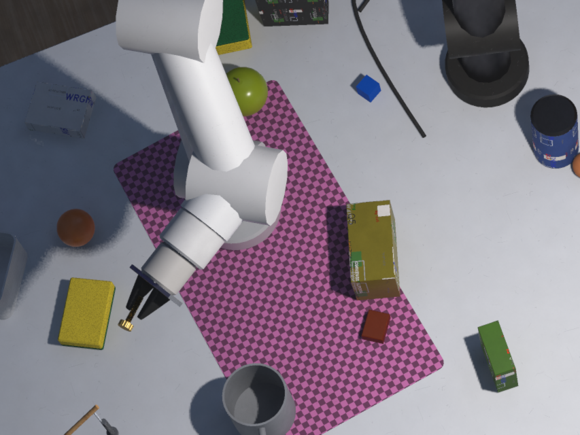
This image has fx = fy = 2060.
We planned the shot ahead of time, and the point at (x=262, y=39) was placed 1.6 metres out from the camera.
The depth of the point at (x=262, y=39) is 1.6 metres.
